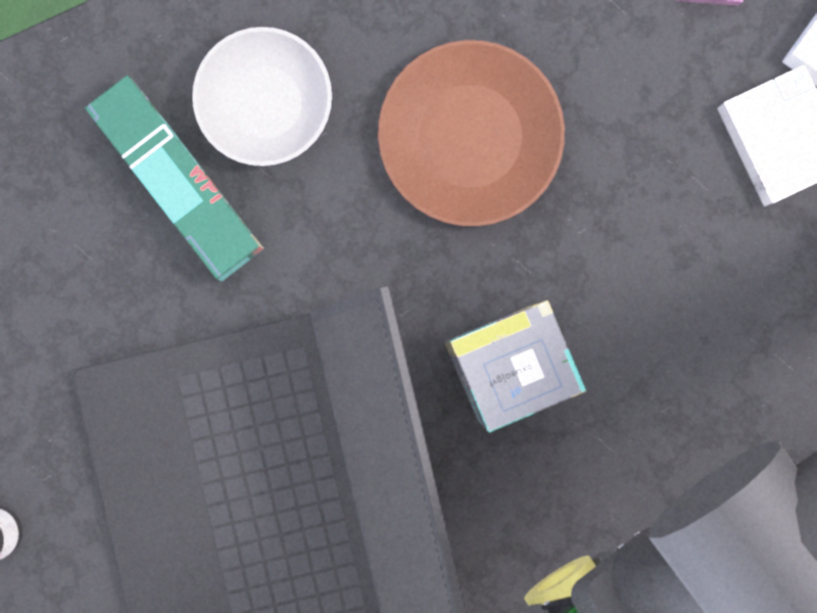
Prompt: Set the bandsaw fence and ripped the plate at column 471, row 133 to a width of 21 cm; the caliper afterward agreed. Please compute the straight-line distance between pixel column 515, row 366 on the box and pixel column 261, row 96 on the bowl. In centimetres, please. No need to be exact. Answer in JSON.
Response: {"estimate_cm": 48}

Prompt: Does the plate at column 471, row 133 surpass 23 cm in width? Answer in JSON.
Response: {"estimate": false}

